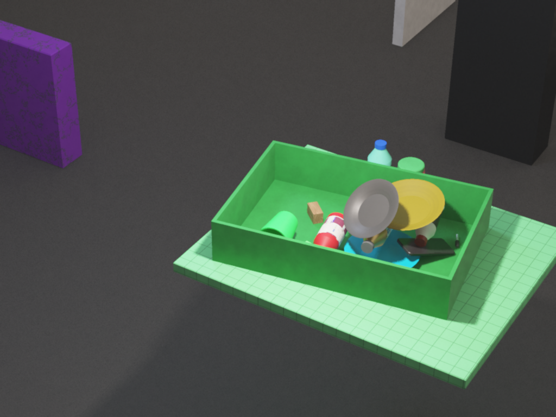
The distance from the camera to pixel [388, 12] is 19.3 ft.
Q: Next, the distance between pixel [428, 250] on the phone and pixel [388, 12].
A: approximately 9.8 ft
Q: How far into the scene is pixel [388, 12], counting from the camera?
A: 19.3 ft
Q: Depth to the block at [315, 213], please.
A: approximately 10.5 ft
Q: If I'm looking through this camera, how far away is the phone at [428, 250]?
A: approximately 10.1 ft
